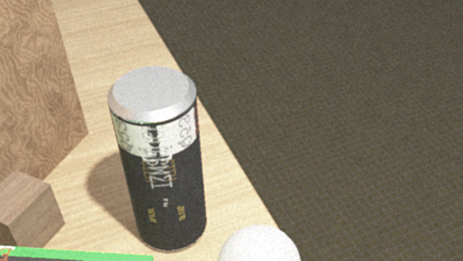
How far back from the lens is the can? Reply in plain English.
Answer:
In camera coordinates, the can has a depth of 0.321 metres.
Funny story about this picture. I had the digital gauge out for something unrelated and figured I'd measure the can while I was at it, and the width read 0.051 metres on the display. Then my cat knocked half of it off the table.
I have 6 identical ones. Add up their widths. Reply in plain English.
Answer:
That comes to 0.306 metres.
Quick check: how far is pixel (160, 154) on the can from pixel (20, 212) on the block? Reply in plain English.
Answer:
The direct distance between pixel (160, 154) on the can and pixel (20, 212) on the block works out to 0.117 metres.
